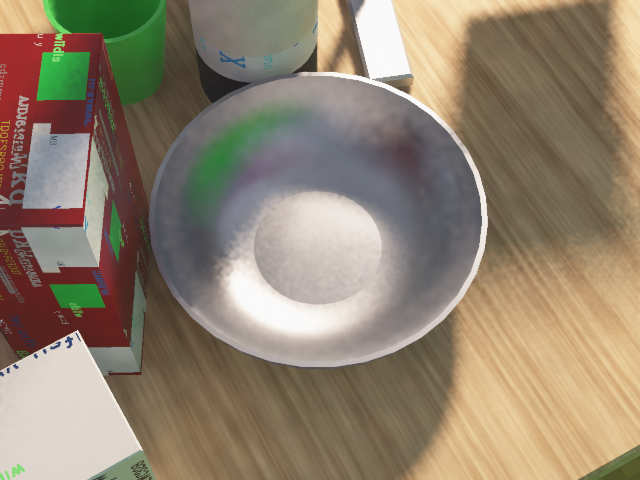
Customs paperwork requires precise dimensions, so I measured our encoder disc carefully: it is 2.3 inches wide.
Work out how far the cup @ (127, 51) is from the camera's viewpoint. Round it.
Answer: 24 inches
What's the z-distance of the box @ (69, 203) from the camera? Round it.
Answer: 17 inches
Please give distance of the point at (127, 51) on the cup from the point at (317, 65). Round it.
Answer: 5 inches
